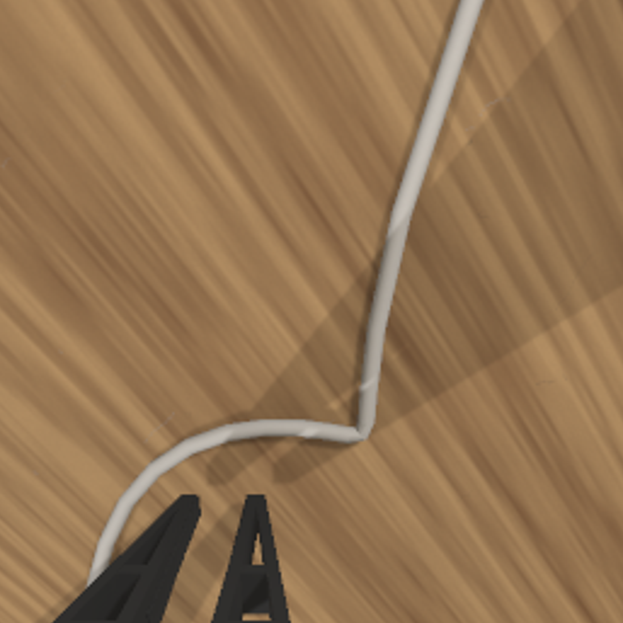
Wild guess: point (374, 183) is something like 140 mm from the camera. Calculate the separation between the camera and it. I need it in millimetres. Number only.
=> 110
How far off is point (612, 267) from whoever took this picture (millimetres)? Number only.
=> 112
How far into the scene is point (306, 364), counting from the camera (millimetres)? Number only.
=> 116
